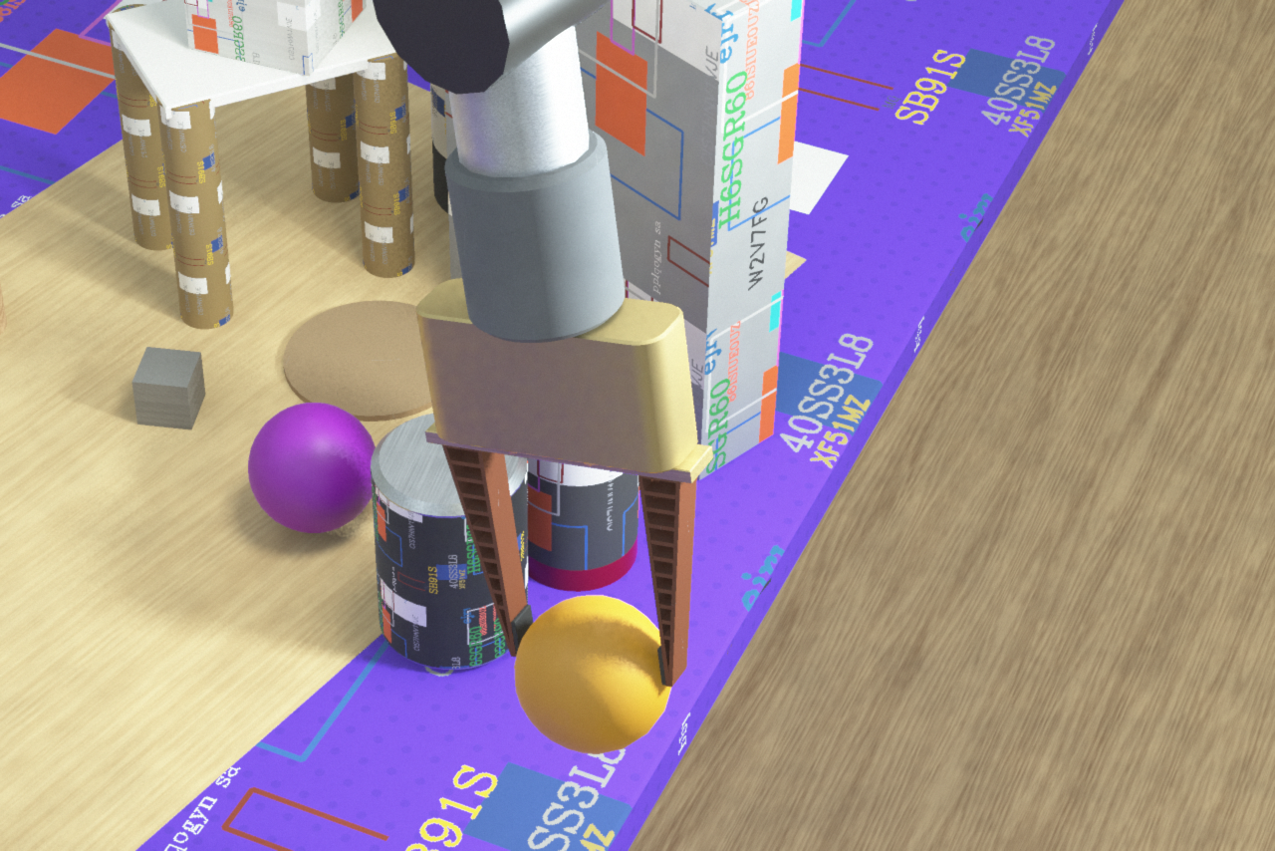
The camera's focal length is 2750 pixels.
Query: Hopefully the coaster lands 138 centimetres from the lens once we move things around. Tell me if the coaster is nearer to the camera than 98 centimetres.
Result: No
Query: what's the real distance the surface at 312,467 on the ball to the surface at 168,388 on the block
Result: The segment joining the surface at 312,467 on the ball and the surface at 168,388 on the block has a length of 13 centimetres.
